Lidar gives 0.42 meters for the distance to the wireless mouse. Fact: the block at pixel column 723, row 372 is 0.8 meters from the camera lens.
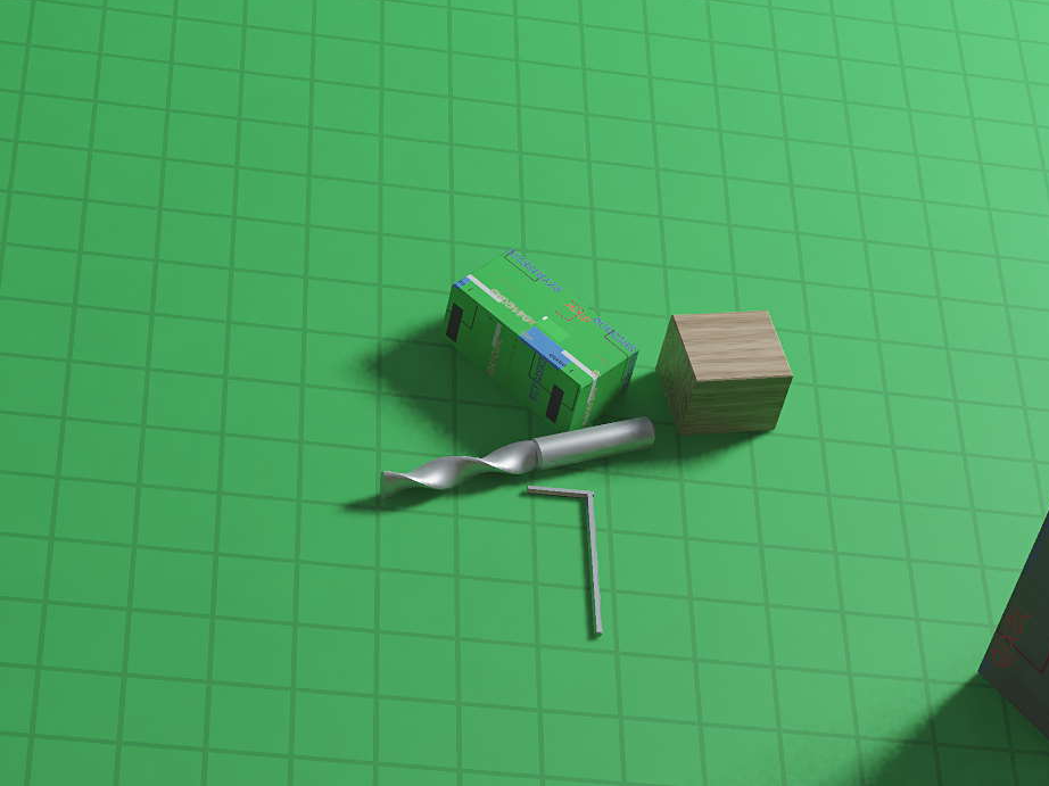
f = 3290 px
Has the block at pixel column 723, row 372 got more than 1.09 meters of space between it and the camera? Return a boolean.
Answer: false
